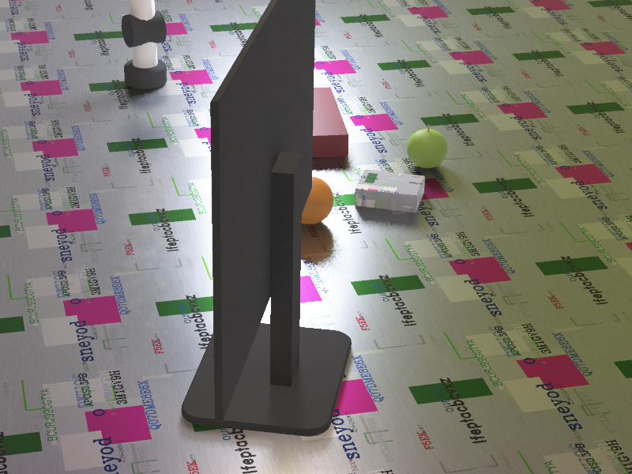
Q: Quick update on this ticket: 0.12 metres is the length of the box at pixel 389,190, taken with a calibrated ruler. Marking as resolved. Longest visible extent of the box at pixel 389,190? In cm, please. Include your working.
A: Physical span = 12.0 cm (from the question)
No estimate is needed, so the answer is 12.0 cm.
